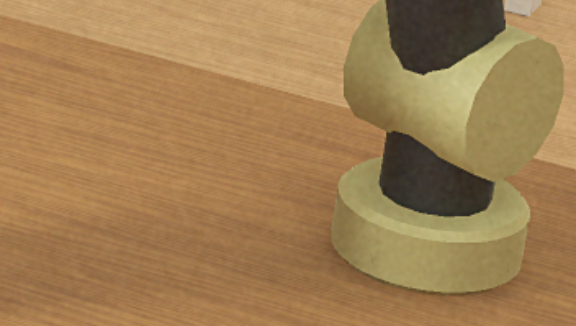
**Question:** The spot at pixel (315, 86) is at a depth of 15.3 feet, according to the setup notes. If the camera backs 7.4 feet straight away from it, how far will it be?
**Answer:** 22.7 feet

